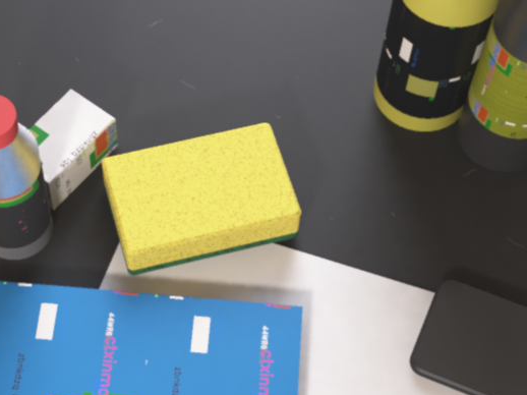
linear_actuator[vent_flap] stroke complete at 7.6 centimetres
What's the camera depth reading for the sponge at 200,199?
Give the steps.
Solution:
Real size ≈ 7.8 cm
Endpoints: (189, 139), (216, 255)
Apparent size = √((216 - 189)² + (255 - 139)²) = 119 px
Focal length ≈ 1230 px
Distance from the camera = focal length × real size / apparent size = 1230 × 7.8 / 119 = 80.6 cm
